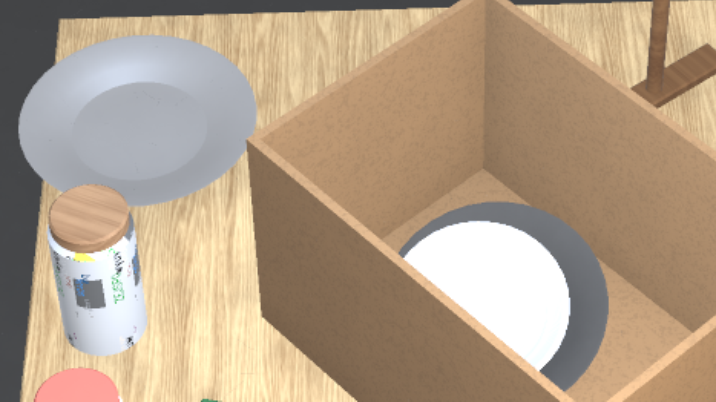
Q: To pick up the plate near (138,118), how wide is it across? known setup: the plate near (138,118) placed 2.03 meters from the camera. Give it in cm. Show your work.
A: Distance = 203.0 cm (as stated)
Edges: (20, 121), (255, 121)
Span in pixels = 255 − 20 = 235 px
Focal length ≈ 2430 px
Actual span = distance × span in pixels ÷ focal length = 203.0 × 235 ÷ 2430 = 19.6 cm
